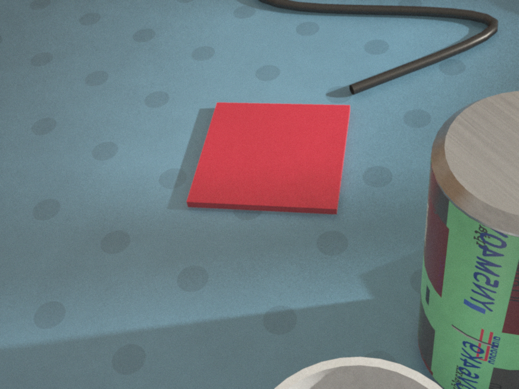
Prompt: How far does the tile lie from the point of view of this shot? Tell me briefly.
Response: Around 41.2 cm.

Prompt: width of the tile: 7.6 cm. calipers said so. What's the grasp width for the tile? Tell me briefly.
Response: According to the information above, 7.6 cm.

